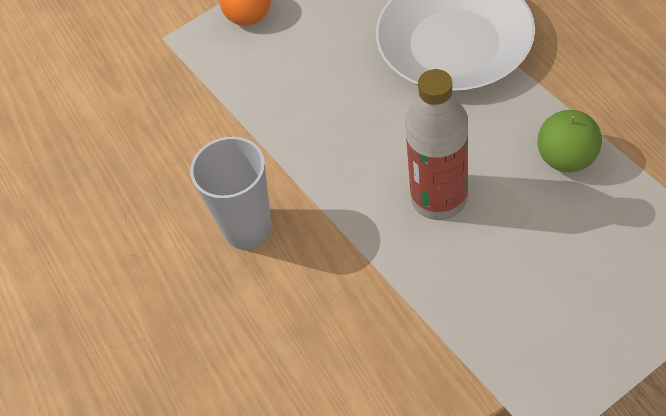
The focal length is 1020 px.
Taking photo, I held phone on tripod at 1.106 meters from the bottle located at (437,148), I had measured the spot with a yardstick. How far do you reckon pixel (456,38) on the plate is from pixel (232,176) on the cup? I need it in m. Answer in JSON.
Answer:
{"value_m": 0.38}
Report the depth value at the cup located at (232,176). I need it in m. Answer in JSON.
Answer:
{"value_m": 1.21}
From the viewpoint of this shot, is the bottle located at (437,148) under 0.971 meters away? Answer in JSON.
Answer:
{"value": false}
